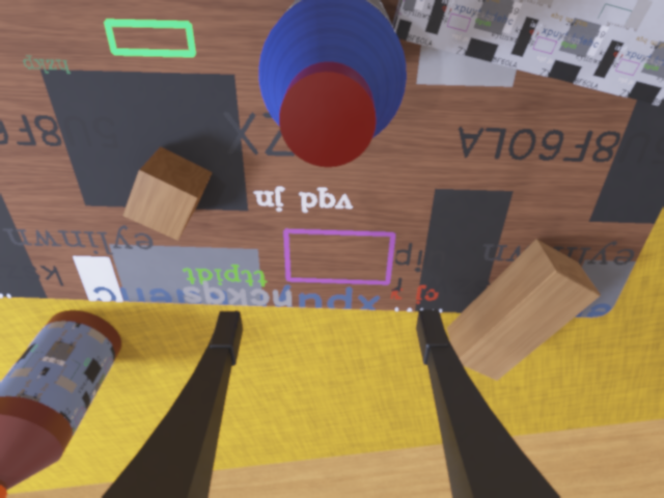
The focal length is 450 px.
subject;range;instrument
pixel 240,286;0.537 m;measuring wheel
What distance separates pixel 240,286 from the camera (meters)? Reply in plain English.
The camera sees pixel 240,286 at a depth of 0.537 m.
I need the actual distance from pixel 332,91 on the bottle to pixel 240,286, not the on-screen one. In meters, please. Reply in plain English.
Taking depth into account, pixel 332,91 on the bottle and pixel 240,286 are 0.384 m apart.
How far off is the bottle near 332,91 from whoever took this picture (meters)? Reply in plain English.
The scene depth at the bottle near 332,91 is 0.185 m.
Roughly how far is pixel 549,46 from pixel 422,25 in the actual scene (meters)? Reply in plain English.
The segment joining pixel 549,46 and pixel 422,25 has a length of 0.101 m.
